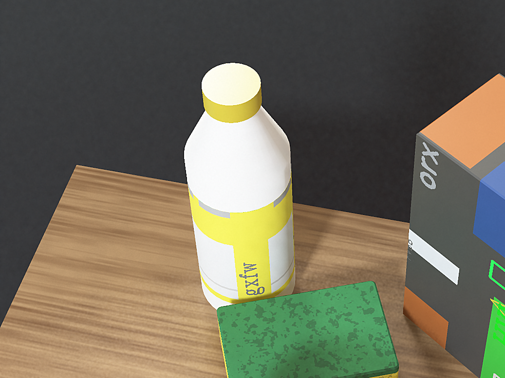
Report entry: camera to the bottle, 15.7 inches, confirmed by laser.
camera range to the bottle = 15.7 inches
